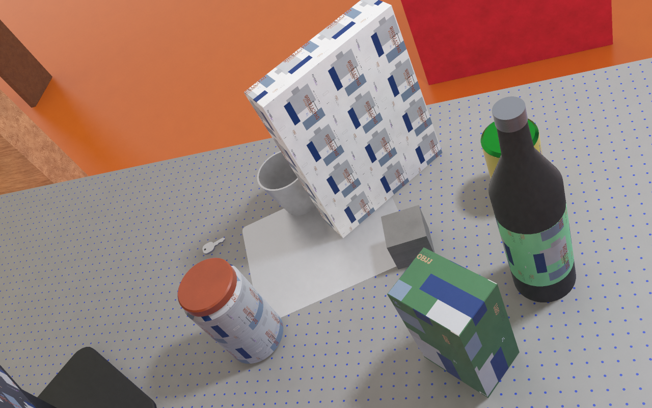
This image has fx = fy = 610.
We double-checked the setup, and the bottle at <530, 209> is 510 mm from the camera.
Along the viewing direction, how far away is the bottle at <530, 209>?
510 mm
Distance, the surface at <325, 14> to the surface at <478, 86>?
871 mm
